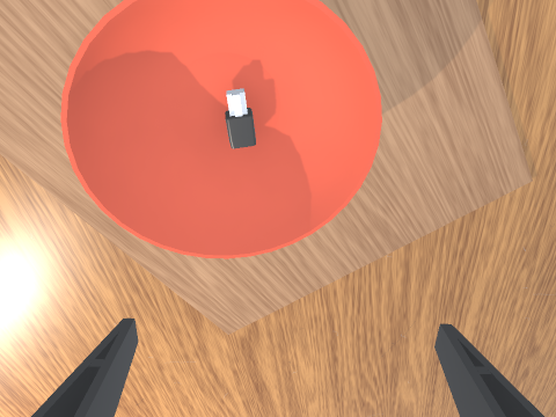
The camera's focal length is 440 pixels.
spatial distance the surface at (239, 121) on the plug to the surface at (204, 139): 3.4 cm
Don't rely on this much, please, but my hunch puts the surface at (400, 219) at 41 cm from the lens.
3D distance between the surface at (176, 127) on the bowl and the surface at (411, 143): 17.3 cm
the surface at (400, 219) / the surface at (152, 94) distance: 22.5 cm
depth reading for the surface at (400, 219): 38 cm
